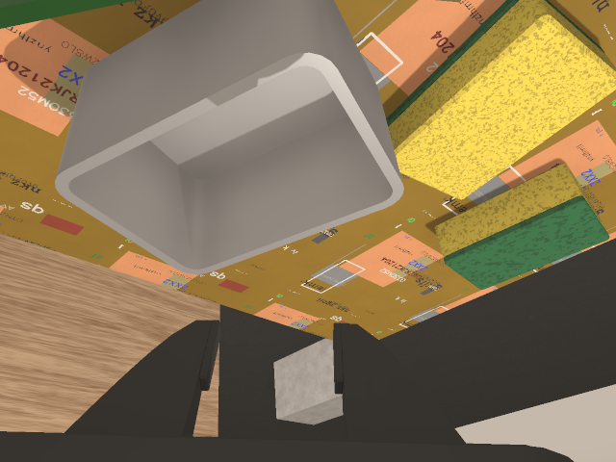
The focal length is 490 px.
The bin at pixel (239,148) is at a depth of 30 centimetres.
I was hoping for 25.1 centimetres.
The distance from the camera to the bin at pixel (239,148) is 30 centimetres.
